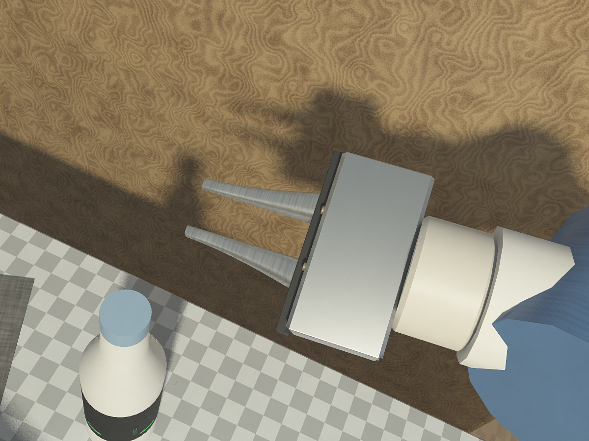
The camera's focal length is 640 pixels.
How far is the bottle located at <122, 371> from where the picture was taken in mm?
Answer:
417
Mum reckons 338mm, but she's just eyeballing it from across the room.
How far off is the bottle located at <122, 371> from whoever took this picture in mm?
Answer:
417
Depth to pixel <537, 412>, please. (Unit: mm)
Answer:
340
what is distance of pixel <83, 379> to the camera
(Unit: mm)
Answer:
440
